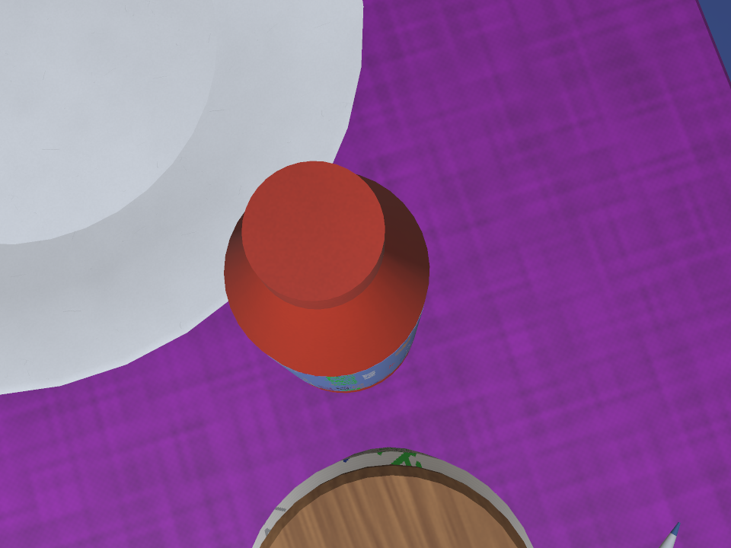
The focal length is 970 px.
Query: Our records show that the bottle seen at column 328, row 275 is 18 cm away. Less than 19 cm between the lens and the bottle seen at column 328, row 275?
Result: Yep.
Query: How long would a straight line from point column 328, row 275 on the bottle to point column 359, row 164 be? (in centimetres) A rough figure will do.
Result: The Euclidean distance from point column 328, row 275 on the bottle to point column 359, row 164 measures 15 cm.
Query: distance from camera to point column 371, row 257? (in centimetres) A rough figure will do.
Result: The distance from the camera to point column 371, row 257 is 18 cm.
